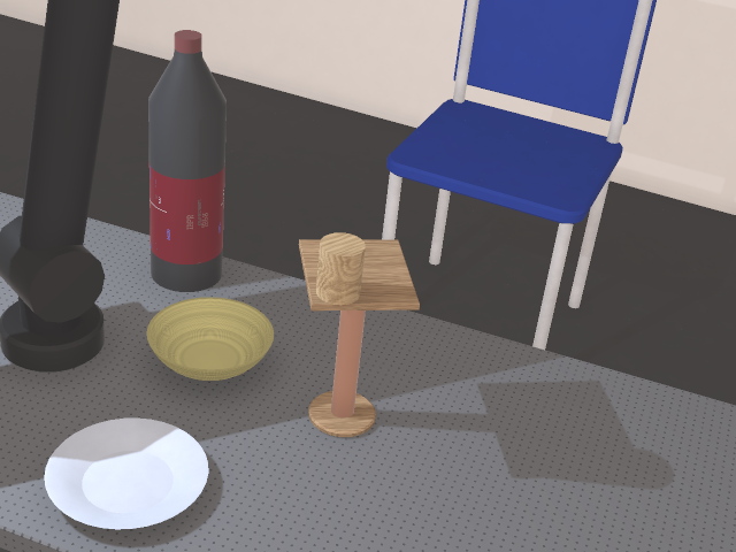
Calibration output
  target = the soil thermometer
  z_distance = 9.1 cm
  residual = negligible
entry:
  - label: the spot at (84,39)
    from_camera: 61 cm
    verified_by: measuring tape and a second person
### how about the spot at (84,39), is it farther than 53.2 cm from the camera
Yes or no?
yes

